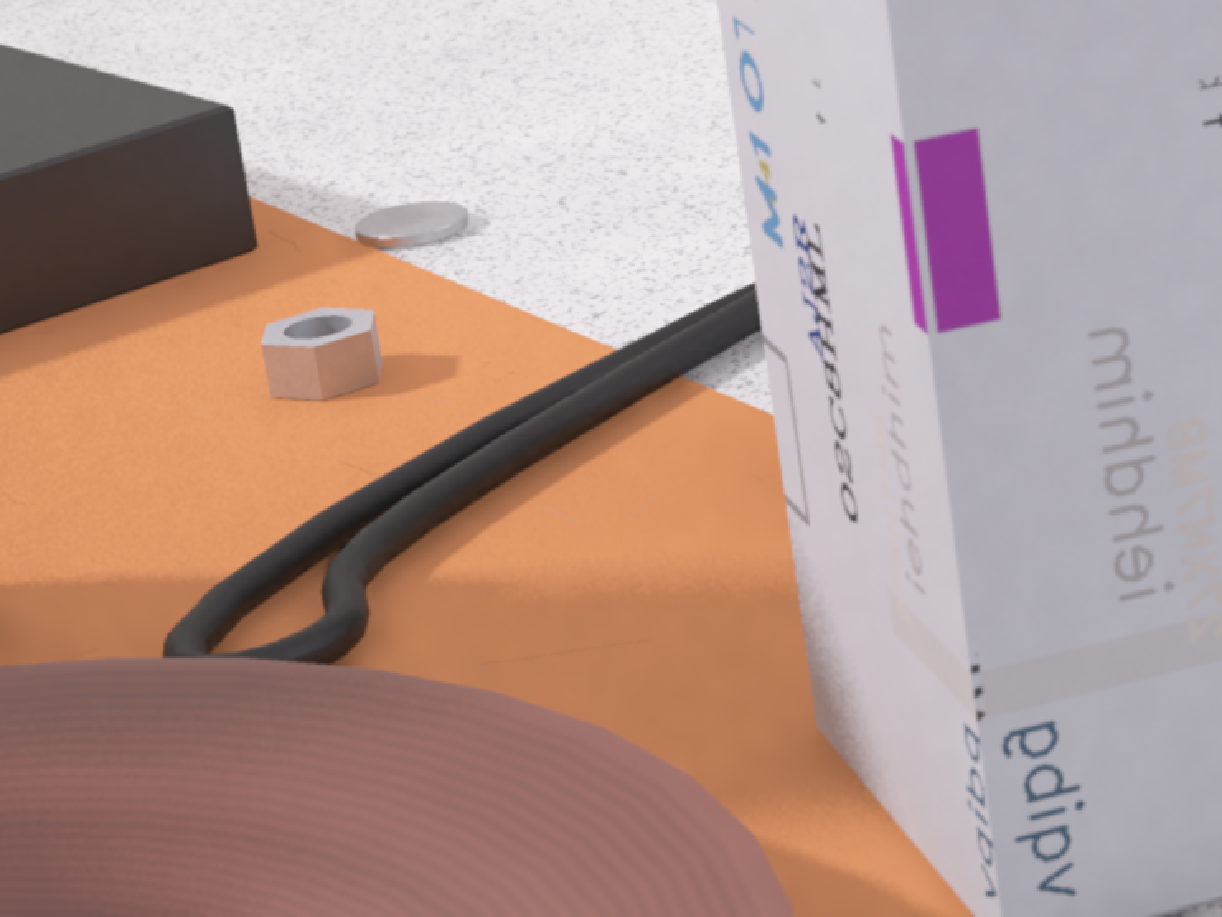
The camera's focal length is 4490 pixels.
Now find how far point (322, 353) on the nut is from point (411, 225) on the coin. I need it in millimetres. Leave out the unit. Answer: 77
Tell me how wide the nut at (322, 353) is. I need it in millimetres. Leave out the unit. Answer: 17
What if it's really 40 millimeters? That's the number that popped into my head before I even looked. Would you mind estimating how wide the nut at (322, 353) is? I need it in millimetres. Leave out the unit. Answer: 17
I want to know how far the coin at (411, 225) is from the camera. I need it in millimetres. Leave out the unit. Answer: 725
